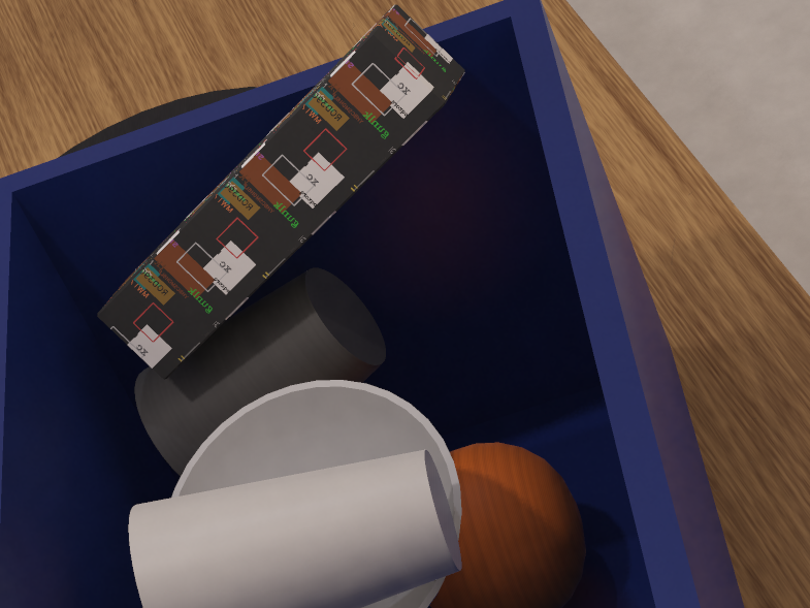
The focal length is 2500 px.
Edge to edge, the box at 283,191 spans 4.2 cm.
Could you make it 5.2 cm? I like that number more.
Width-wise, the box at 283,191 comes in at 4.2 cm.
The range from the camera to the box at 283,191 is 103.8 cm.
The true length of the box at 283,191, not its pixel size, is 18.5 cm.
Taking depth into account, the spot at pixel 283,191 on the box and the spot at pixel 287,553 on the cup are 17.8 cm apart.
